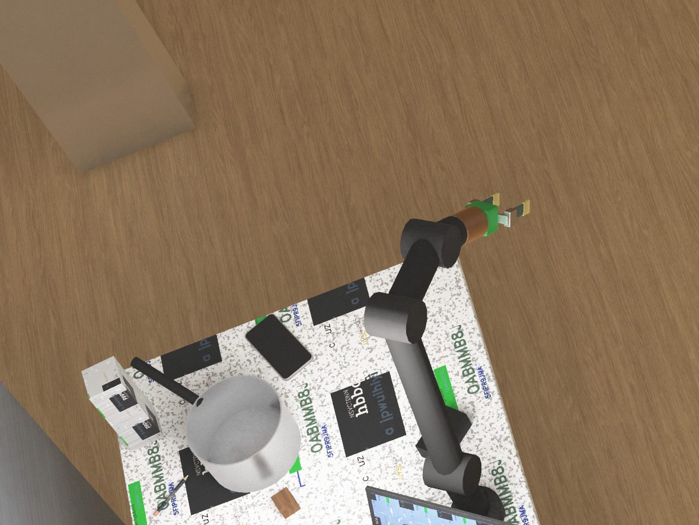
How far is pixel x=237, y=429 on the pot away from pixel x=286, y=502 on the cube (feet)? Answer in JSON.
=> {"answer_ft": 0.8}
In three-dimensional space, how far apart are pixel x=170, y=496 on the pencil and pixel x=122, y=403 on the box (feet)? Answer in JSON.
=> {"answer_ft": 0.7}
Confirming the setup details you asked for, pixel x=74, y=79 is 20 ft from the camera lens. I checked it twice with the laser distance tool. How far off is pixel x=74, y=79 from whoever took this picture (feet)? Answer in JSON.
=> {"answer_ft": 20}
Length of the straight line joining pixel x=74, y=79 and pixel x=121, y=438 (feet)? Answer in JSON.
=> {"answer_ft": 4.9}
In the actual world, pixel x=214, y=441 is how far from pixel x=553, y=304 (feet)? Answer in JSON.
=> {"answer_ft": 3.6}
